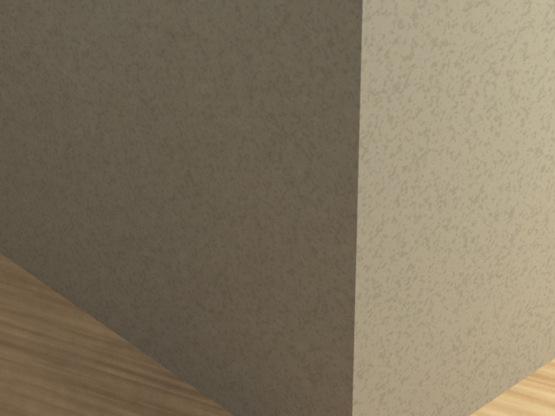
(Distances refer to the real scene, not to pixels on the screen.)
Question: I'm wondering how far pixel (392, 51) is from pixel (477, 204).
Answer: 0.098 meters

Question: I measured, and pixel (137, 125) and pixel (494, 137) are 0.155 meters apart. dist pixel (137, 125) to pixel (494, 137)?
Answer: 0.155 meters

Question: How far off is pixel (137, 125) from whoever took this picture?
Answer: 0.682 meters

